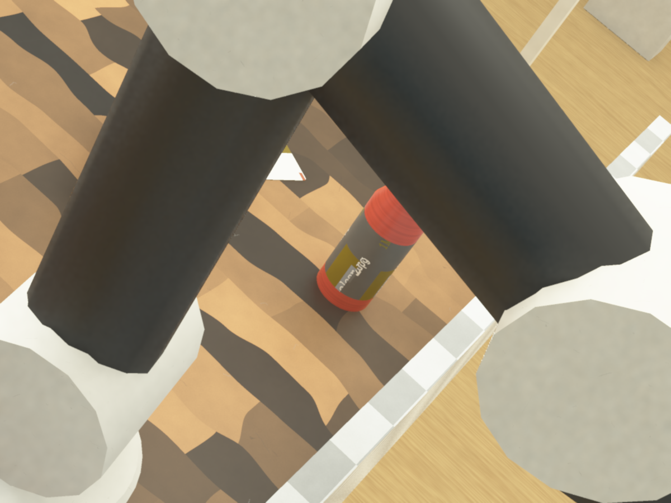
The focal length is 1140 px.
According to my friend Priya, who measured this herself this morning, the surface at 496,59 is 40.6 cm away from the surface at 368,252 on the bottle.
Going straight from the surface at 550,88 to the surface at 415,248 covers 213.5 cm.
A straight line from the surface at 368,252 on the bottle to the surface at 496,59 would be 40.6 cm long.
